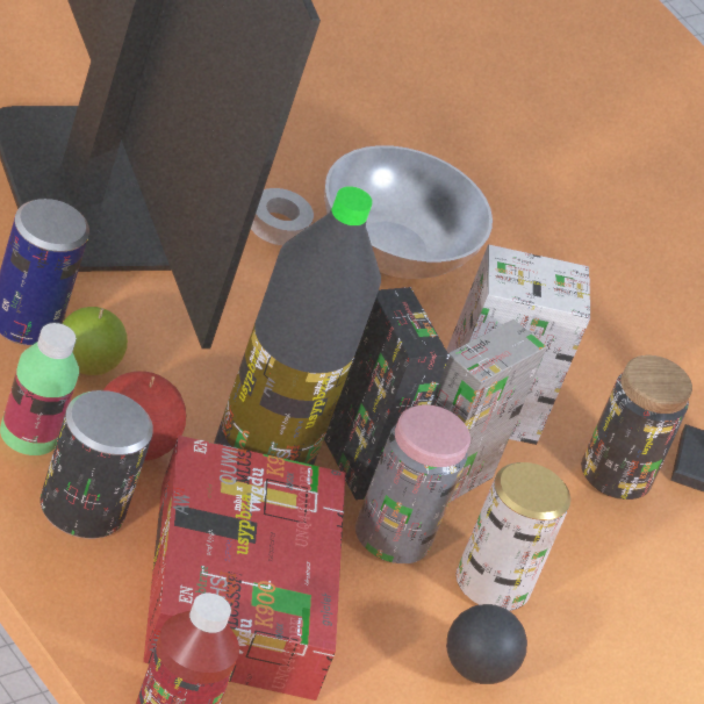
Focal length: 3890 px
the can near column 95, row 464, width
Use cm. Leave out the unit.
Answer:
7
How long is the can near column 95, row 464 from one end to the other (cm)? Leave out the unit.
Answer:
13
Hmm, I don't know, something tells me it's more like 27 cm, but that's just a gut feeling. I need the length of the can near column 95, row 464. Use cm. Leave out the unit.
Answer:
13
